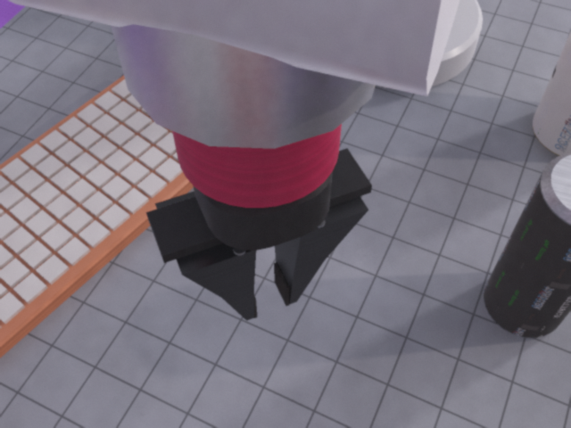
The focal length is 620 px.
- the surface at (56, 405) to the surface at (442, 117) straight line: 370 millimetres.
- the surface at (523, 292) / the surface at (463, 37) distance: 256 millimetres.
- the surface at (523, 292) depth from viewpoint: 372 millimetres.
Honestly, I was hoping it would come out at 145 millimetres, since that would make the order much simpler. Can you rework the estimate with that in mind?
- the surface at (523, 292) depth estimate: 372 millimetres.
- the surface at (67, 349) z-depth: 417 millimetres.
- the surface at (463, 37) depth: 534 millimetres.
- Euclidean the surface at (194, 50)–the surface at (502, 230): 366 millimetres.
